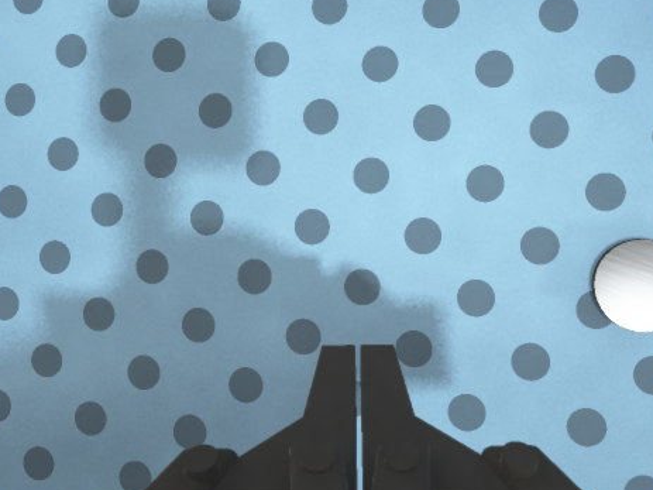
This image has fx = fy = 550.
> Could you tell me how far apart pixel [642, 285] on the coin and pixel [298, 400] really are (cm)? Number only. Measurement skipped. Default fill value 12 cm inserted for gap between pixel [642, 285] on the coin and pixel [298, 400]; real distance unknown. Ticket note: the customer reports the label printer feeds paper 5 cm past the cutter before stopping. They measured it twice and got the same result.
9.8
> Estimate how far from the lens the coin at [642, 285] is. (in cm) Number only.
14.1
